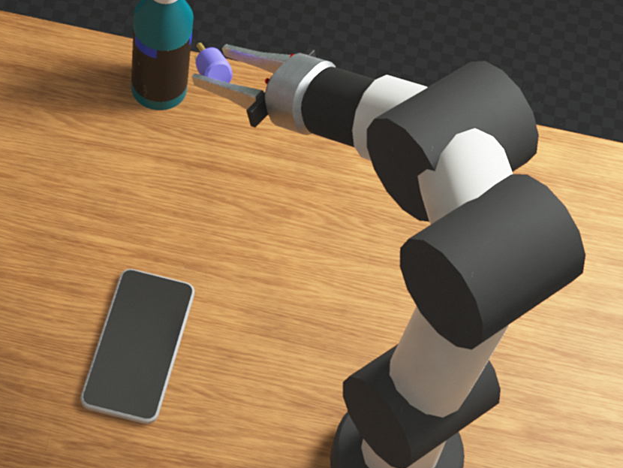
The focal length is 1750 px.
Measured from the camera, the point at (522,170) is 1.8 meters away.
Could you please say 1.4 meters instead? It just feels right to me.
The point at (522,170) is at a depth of 1.8 meters.
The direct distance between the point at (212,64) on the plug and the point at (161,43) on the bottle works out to 0.2 meters.
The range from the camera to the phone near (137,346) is 1.6 meters.
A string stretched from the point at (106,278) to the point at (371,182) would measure 0.3 meters.
